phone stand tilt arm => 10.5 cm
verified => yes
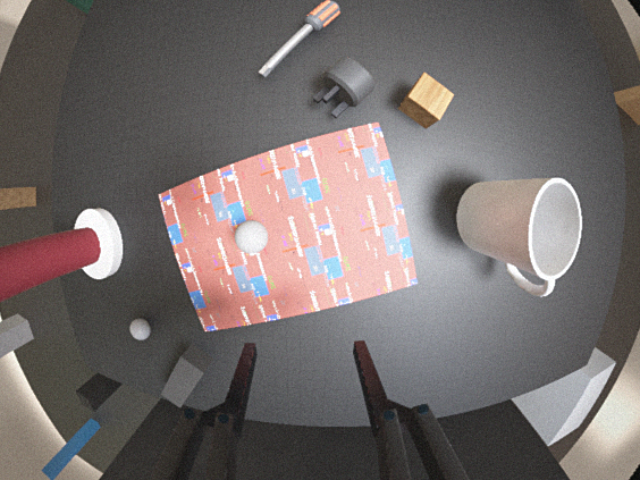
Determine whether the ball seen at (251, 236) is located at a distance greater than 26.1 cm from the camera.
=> No.
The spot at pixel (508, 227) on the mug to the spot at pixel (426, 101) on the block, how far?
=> 12.2 cm.
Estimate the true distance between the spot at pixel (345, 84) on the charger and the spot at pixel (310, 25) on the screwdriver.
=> 9.1 cm.
